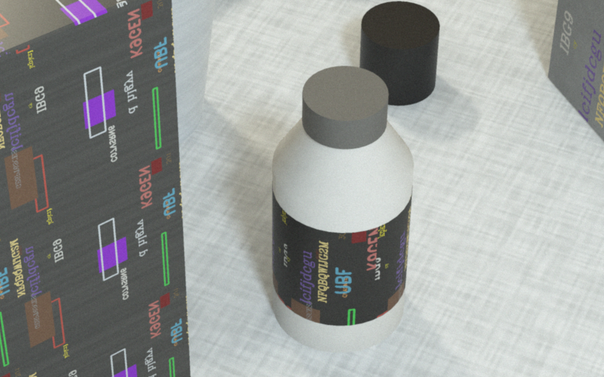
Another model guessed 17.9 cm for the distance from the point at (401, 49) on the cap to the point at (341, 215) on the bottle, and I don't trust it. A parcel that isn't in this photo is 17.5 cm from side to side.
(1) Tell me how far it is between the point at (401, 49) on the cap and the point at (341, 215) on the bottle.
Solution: Around 15.3 cm
